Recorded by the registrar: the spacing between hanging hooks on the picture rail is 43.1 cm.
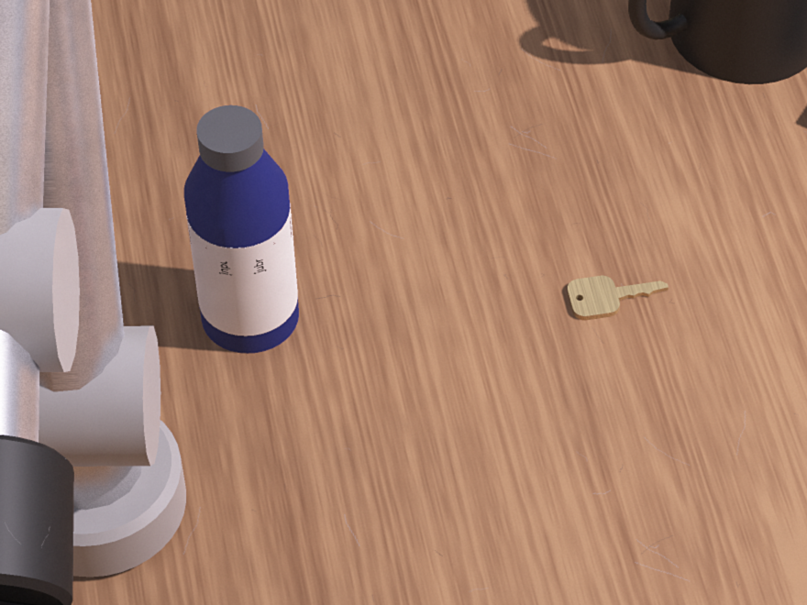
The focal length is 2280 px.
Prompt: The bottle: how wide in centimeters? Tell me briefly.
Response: Edge to edge, the bottle spans 4.9 cm.

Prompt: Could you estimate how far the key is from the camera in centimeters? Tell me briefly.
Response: Seen from the camera, the key lies at a depth of 118.1 cm.

